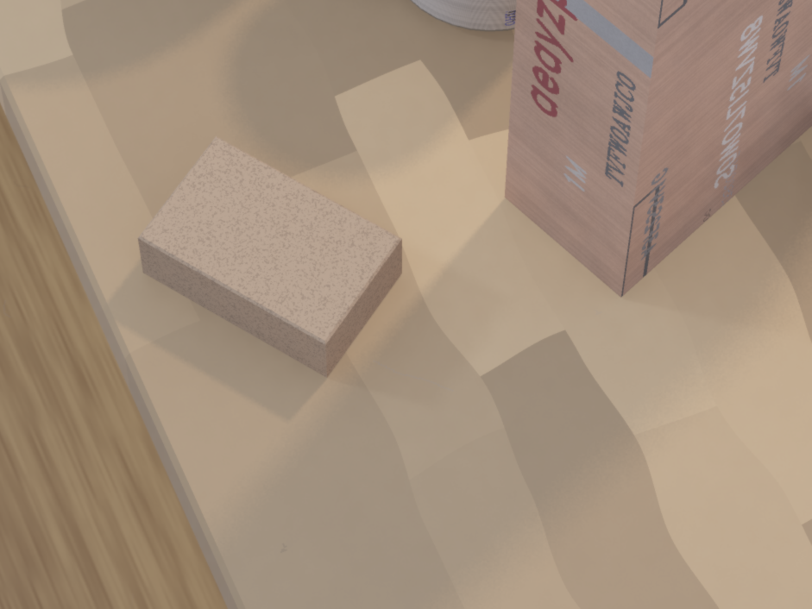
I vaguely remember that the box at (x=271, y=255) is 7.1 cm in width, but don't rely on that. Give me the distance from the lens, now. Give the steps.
Physical size ~ 5.2 cm
Opposite edges: (231, 323), (308, 187)
Size in pixels = sqrt((308 - 231)**2 + (323 - 187)**2) = 156 px
Focal length ~ 3070 px
Depth = focal length * physical size / size in pixels = 3070 * 5.2 / 156 = 102.3 cm
